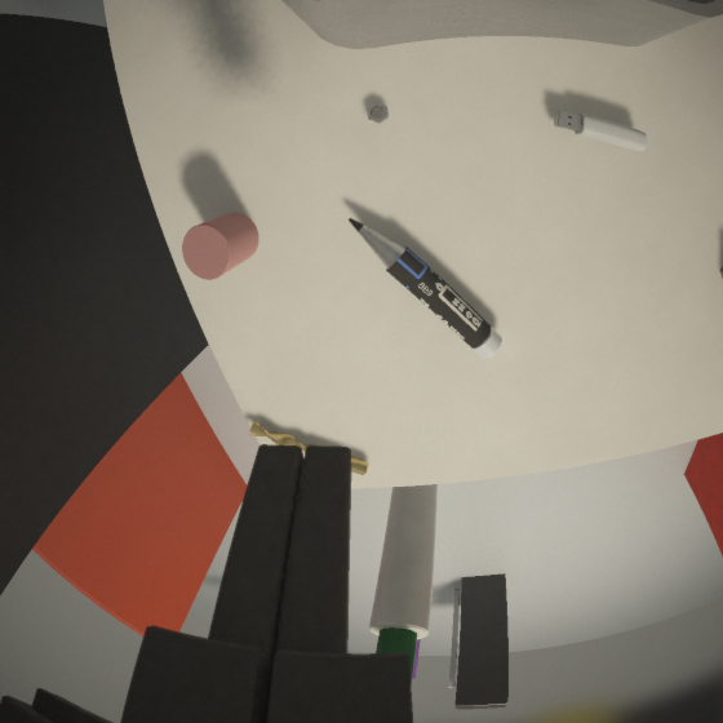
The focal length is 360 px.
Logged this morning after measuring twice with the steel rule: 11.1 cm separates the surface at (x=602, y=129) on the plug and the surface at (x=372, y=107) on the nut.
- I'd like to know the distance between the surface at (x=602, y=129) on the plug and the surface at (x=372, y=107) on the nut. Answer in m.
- It comes to 0.111m.
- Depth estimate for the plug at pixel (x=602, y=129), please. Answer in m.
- 0.12m.
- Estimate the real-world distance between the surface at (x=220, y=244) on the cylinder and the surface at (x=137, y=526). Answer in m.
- Straight line: 1.365m.
